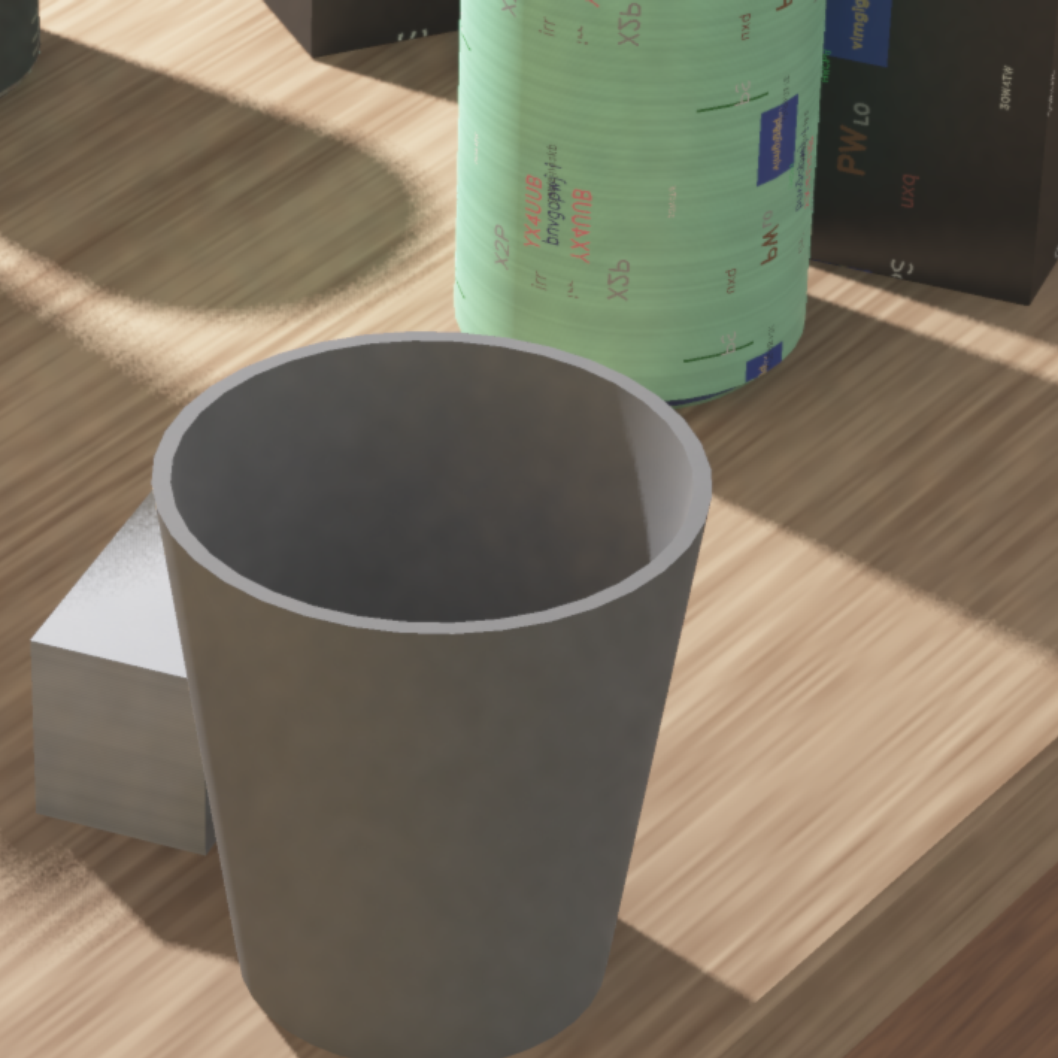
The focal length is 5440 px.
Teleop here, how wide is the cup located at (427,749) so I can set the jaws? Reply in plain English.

The physical width of the cup located at (427,749) comes out to 7.9 centimeters.

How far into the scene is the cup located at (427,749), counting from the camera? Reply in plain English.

The camera is separated from the cup located at (427,749) by 85 centimeters.

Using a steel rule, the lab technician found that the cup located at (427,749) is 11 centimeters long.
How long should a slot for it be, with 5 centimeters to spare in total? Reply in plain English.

That comes to 16 centimeters.

